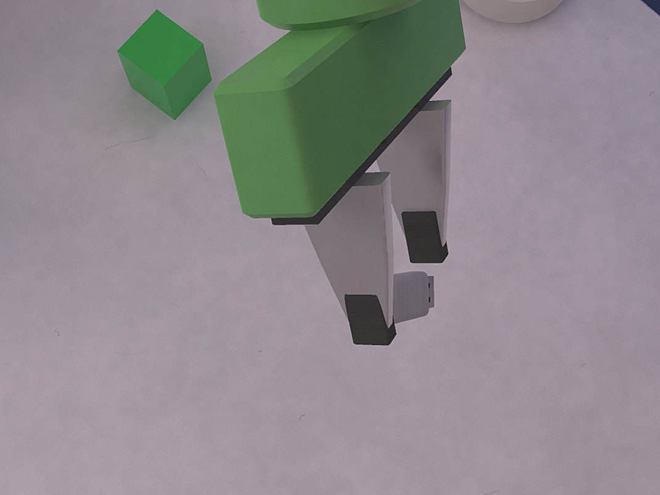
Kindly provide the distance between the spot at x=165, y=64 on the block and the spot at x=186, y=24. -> 7.5 centimetres
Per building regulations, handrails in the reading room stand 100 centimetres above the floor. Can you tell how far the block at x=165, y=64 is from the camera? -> 70.3 centimetres
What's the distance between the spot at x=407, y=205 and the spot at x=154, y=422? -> 31.2 centimetres
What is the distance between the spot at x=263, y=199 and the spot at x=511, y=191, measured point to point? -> 42.7 centimetres
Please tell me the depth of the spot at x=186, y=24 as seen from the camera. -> 76.8 centimetres
